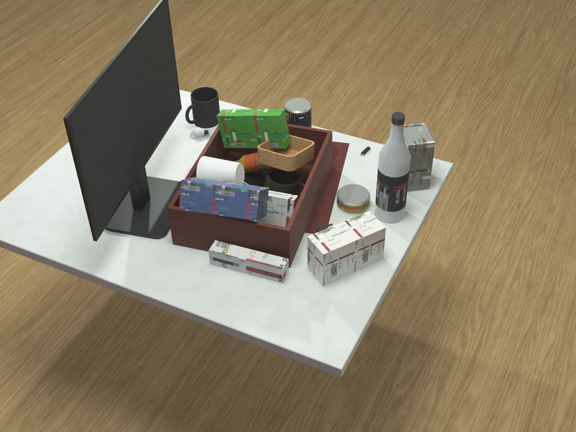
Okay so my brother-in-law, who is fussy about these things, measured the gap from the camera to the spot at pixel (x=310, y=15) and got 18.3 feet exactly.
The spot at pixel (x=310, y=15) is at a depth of 18.3 feet.
